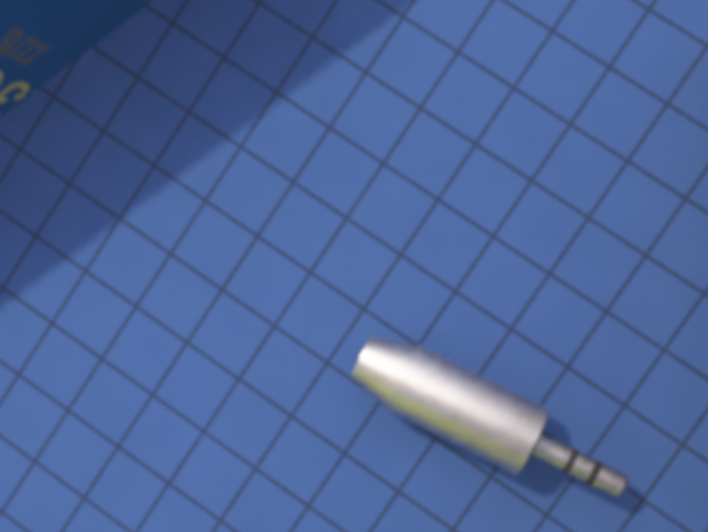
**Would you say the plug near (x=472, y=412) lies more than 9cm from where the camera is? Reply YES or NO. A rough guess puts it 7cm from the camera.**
YES

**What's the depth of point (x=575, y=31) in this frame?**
About 17cm

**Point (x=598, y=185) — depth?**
About 16cm

